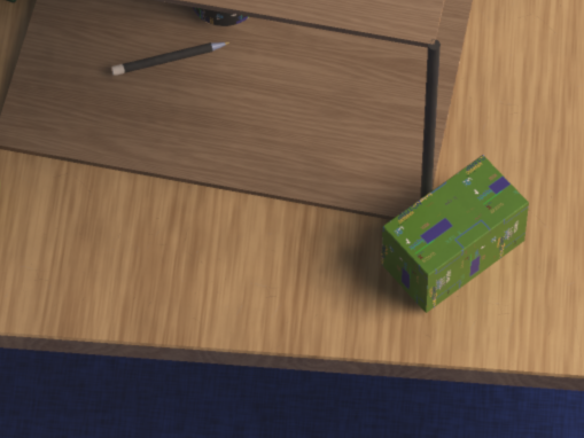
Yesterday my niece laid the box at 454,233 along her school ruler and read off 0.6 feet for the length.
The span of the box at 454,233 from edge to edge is 0.4 feet.
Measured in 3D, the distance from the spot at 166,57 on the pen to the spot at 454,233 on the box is 1.5 feet.
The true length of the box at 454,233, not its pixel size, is 0.6 feet.
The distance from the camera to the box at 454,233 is 11.4 feet.
